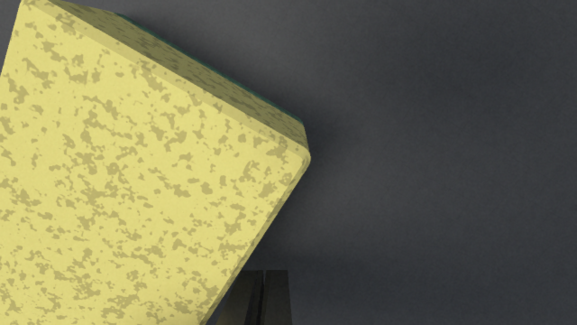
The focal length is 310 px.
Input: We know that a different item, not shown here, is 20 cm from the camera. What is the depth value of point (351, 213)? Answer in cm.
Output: 12.1 cm
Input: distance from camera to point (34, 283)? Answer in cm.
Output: 8.5 cm
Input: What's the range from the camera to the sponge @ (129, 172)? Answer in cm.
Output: 7.4 cm
